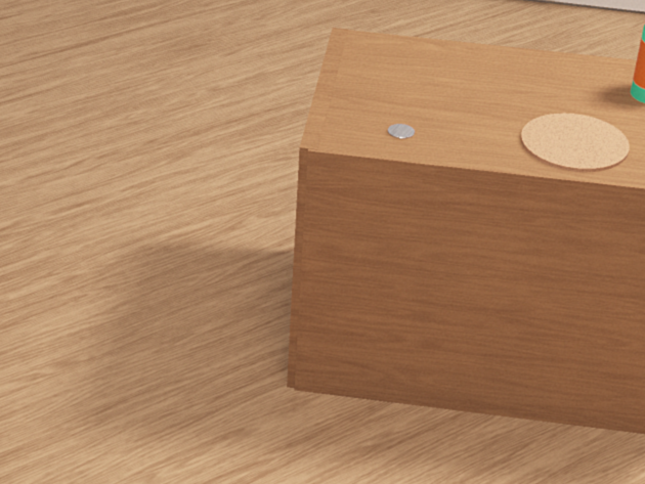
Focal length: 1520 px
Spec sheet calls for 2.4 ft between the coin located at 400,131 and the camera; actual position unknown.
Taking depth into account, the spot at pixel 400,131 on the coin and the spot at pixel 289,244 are 1.3 ft apart.
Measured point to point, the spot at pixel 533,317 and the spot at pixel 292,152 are 1.9 ft apart.
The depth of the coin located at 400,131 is 4.8 ft.
